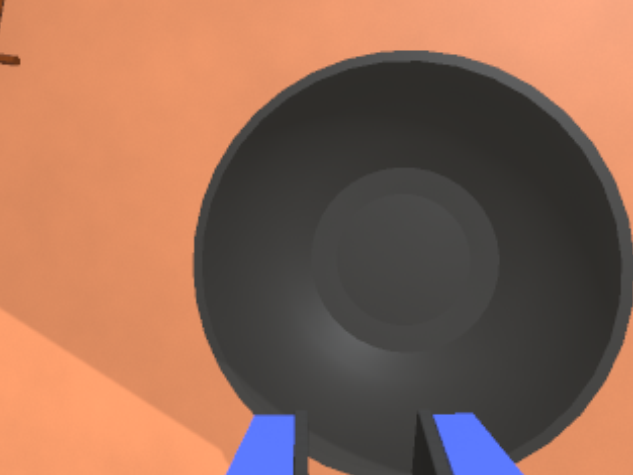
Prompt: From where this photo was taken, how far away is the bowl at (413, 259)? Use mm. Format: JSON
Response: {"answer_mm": 187}

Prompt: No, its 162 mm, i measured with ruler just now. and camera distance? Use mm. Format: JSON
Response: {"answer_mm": 162}

